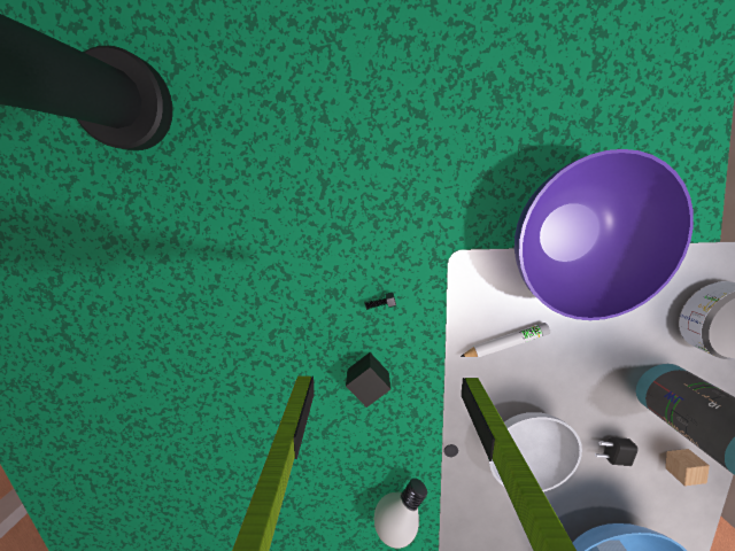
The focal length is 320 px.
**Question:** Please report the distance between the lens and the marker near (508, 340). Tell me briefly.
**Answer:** 37.9 cm from the camera.

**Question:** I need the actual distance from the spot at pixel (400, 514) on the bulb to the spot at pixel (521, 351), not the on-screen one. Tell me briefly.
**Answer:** Straight line: 25.3 cm.

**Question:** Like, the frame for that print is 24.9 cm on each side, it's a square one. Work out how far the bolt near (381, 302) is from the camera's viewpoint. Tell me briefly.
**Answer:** Its depth is about 36.9 cm.

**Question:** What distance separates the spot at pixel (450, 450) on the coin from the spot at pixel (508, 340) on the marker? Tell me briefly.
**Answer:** I get 17.4 cm.

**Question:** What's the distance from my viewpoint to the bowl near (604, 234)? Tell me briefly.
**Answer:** 35.6 cm or so.

